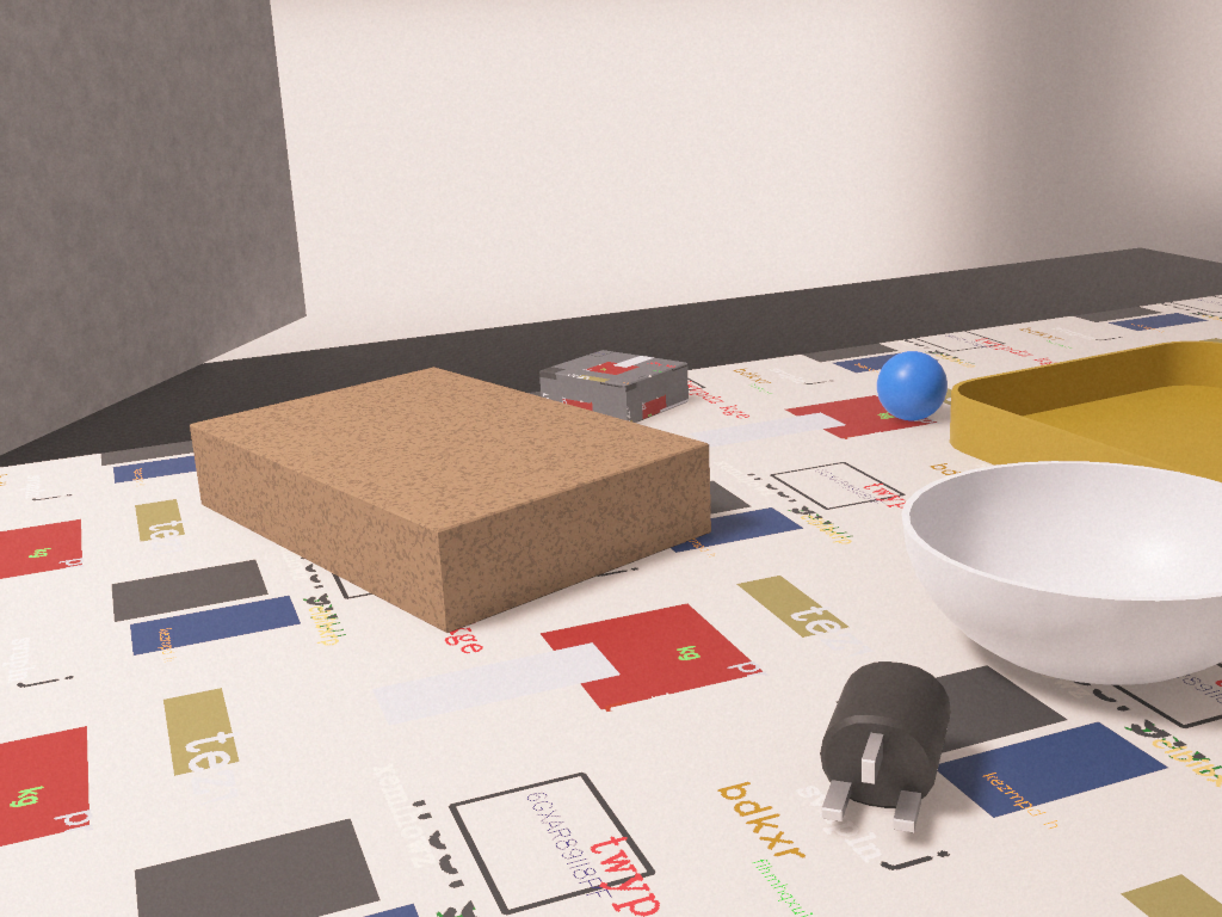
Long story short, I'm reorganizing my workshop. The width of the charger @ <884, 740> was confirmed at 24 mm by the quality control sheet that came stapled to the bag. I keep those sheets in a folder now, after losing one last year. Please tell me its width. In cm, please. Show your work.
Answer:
Physical span = 2.4 cm, as given
So the width is 2.4 cm.
